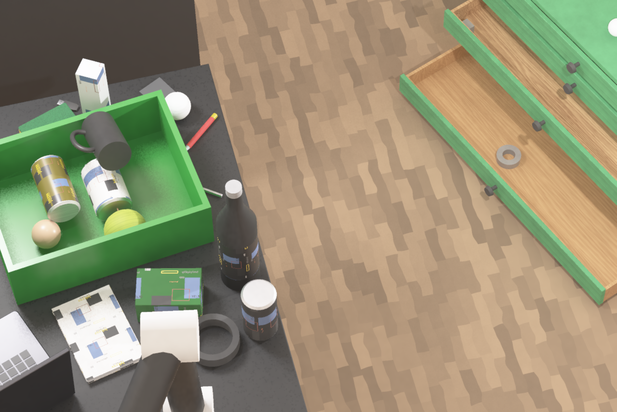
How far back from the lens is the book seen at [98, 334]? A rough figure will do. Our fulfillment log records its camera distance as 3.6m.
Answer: 3.6m from the camera.
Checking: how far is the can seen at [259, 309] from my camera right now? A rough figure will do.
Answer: The camera is 3.5m from the can seen at [259, 309].
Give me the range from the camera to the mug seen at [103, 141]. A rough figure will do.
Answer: 3.7m.
